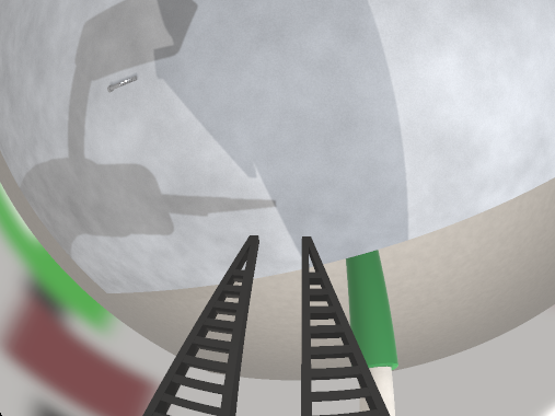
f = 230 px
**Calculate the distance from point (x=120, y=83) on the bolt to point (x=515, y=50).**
approximately 240 millimeters

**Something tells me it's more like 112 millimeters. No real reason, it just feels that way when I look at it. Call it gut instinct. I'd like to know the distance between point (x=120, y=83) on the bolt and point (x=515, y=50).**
approximately 240 millimeters

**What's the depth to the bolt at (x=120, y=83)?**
approximately 108 millimeters

